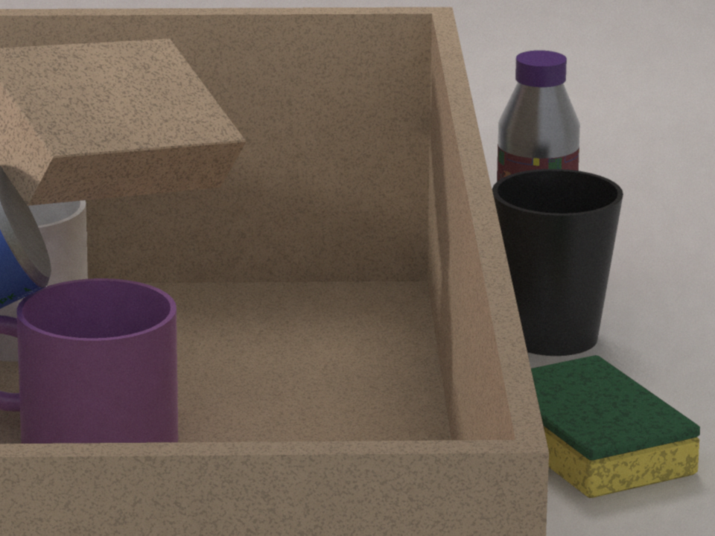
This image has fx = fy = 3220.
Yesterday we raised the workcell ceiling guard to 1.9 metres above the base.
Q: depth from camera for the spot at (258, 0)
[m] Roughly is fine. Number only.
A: 2.4
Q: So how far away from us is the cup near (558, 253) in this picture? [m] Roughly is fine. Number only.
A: 1.8
